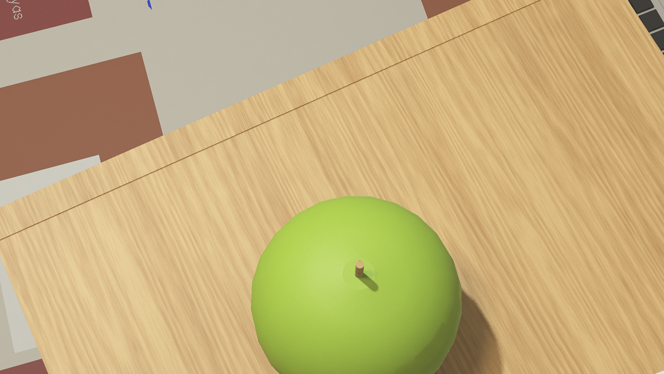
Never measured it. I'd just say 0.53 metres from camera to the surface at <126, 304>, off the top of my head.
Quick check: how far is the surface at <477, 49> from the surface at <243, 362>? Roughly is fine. Roughly 0.15 metres
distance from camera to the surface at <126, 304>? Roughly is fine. Roughly 0.41 metres
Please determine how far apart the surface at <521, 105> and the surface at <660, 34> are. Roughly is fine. Roughly 0.56 metres
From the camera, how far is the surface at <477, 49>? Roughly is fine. Roughly 0.44 metres
